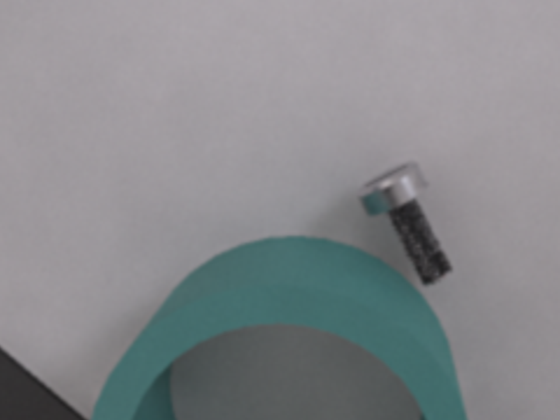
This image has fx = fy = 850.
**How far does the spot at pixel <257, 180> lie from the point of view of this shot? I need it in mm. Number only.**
244

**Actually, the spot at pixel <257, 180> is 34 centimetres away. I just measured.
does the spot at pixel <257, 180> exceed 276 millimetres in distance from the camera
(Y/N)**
Y

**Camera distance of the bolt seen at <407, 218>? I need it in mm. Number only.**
318

